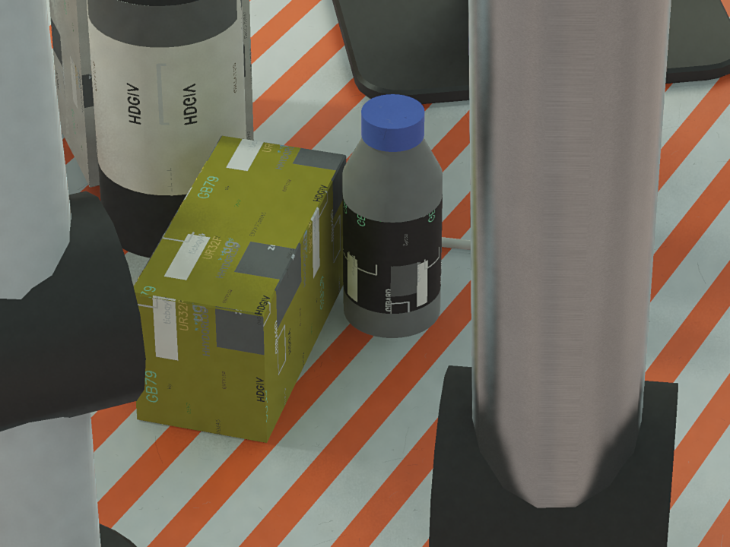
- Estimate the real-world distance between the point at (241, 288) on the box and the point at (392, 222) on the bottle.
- 0.09 meters.
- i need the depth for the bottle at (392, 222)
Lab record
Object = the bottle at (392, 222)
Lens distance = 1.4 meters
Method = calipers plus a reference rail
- 1.4 meters.
